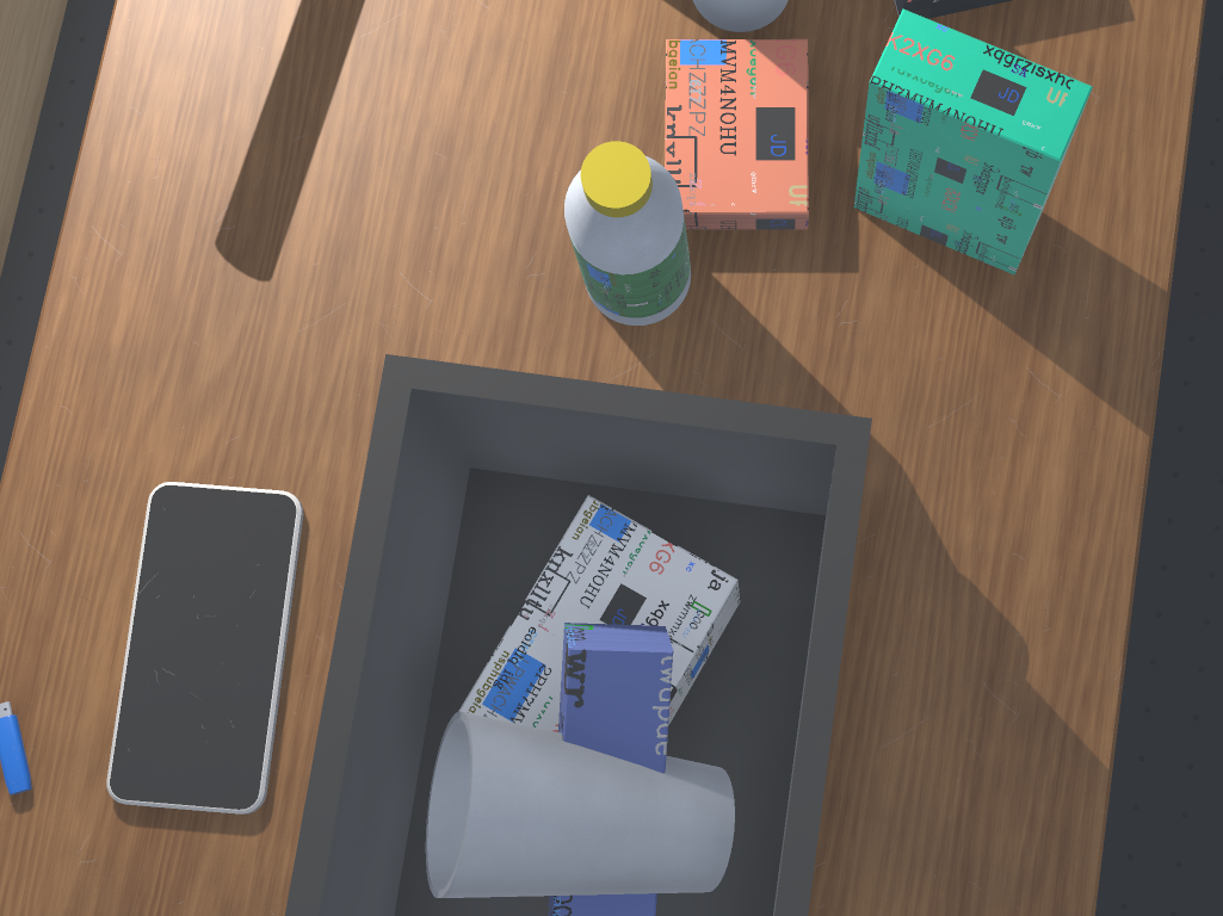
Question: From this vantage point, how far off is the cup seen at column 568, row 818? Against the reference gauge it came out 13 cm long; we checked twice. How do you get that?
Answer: True size = 13.0 cm (given)
Edges: (428, 804), (734, 804)
Apparent size = 734 - 428 = 306 px
Focal length ~ 2070 px
Distance from the camera = focal length * true size / apparent size = 2070 * 13.0 / 306 = 87.9 cm
